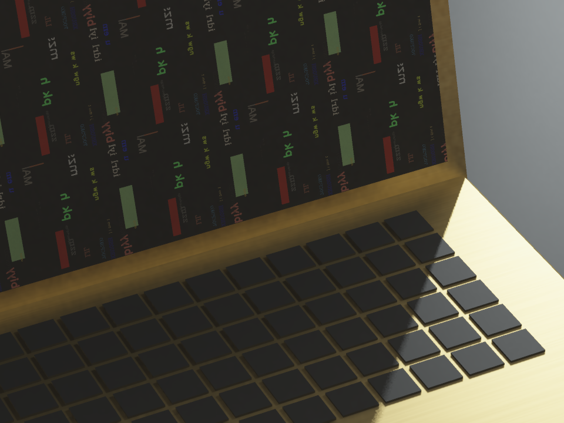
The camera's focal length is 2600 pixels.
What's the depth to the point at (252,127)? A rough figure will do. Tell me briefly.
It's 111 centimetres away.
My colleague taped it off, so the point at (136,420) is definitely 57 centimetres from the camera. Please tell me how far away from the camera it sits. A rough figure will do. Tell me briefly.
Based on your figure, 57 centimetres.
